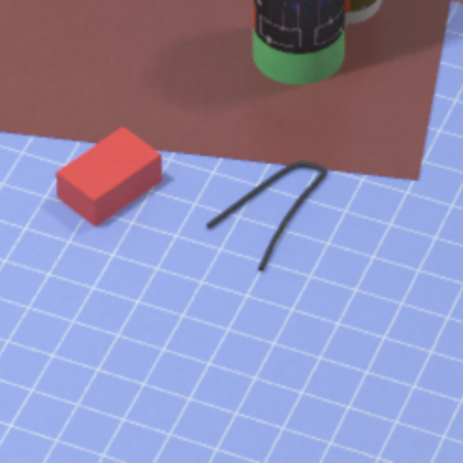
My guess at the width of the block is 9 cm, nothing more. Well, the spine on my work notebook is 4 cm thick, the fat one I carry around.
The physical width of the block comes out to 6 cm.
